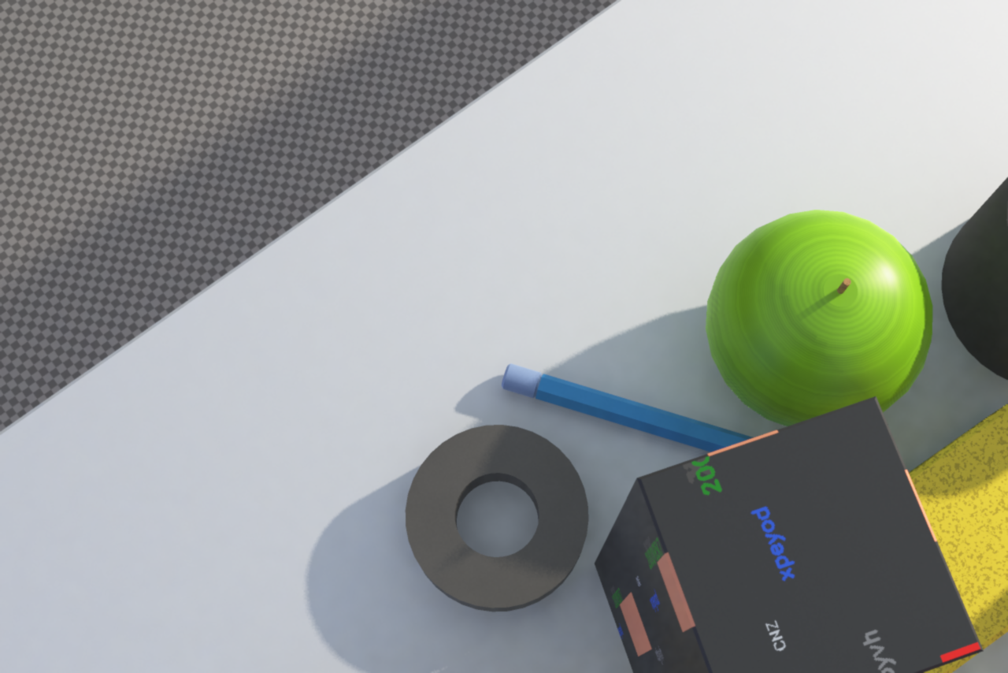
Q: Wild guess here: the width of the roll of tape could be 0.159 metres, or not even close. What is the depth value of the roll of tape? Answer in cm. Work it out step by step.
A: Actual size: about 6.9 cm
Edge pixels: (405, 518), (588, 518)
Size in pixels = 588 - 405 = 183 px
Focal length: about 1390 px
Distance from the camera = focal length * actual size / size in pixels = 1390 * 6.9 / 183 = 52.4 cm
